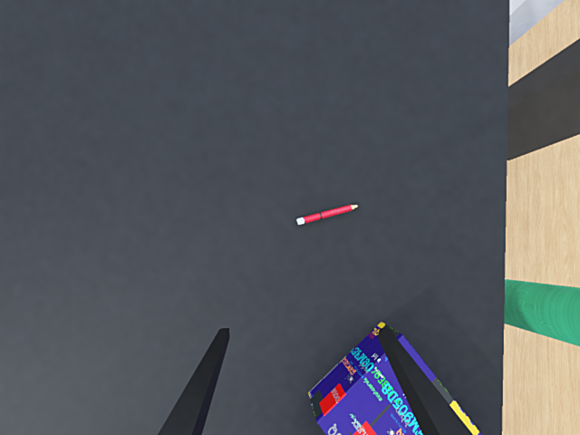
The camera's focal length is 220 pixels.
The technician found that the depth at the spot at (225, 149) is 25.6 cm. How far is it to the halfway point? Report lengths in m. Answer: 0.128
